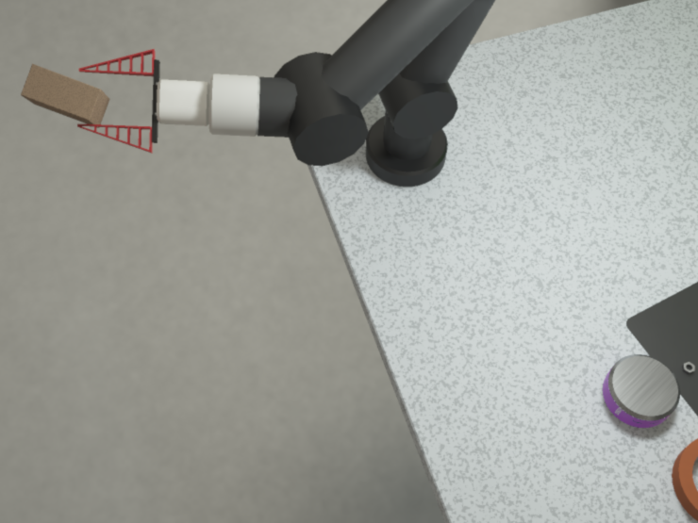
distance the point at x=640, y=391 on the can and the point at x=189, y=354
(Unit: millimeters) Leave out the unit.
1199
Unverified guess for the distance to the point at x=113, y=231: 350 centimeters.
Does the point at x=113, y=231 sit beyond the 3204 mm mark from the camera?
No
